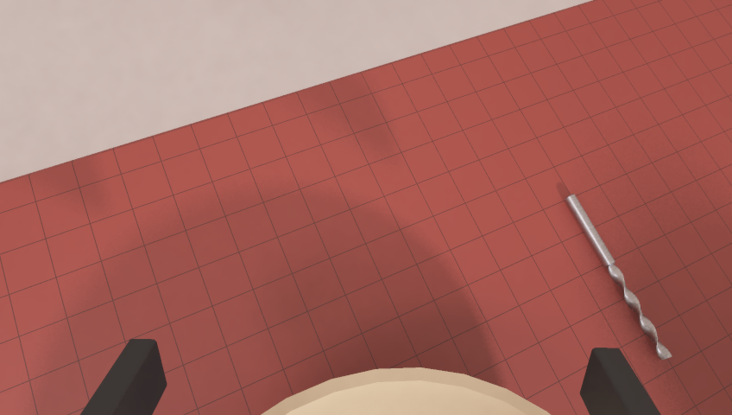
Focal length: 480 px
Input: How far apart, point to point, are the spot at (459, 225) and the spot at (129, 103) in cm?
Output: 101.4
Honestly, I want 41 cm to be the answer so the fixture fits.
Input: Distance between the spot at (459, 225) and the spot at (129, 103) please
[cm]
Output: 101.4
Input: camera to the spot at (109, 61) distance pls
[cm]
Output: 103.5
